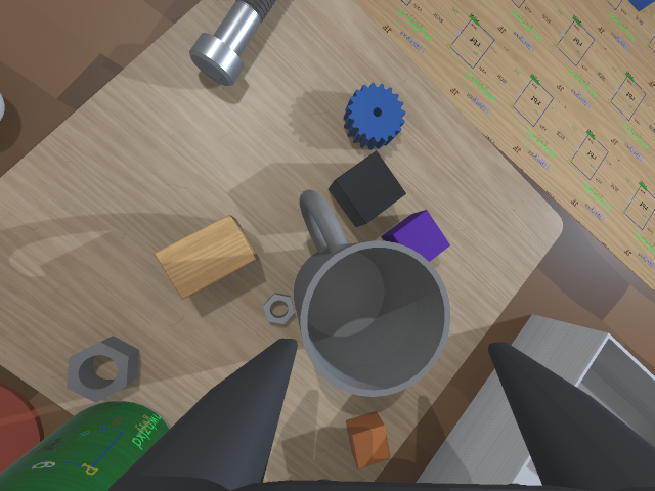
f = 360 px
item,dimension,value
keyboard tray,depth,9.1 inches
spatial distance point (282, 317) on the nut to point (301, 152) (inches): 4.7
